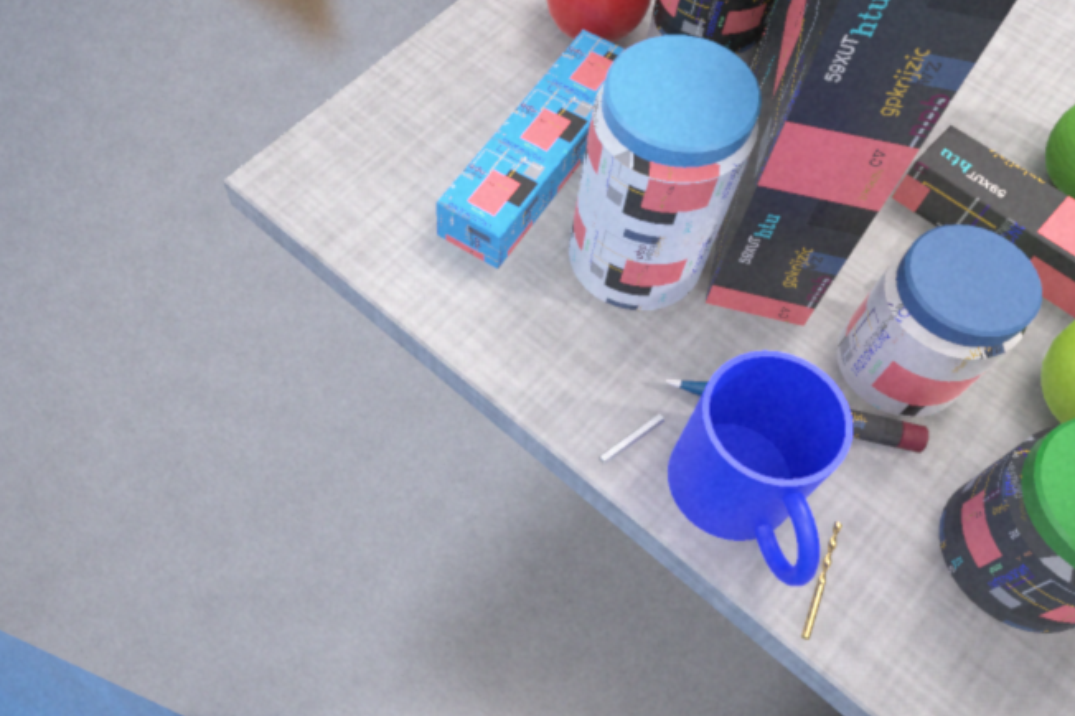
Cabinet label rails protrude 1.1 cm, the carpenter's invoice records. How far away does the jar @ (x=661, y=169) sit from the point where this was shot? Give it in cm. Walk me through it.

Actual span ≈ 7.9 cm
Endpoints: (587, 142), (729, 201)
Apparent span = sqrt((729 - 587)^2 + (201 - 142)^2) = 154 px
Focal length ≈ 930 px
Depth = focal length * actual span / apparent span = 930 * 7.9 / 154 = 47.7 cm
